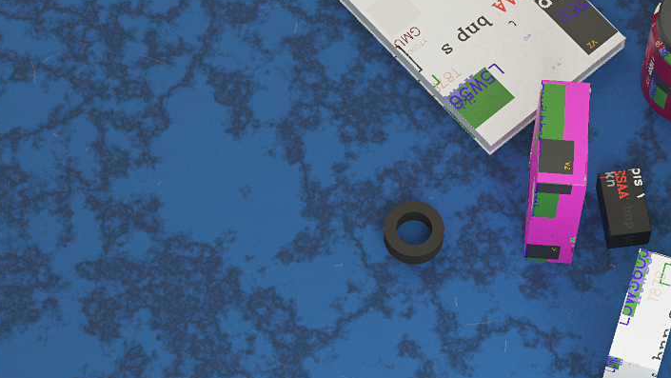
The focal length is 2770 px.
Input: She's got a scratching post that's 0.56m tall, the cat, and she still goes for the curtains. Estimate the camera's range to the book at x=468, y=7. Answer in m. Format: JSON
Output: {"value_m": 2.52}
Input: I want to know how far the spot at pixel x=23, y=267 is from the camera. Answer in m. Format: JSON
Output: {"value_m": 2.44}
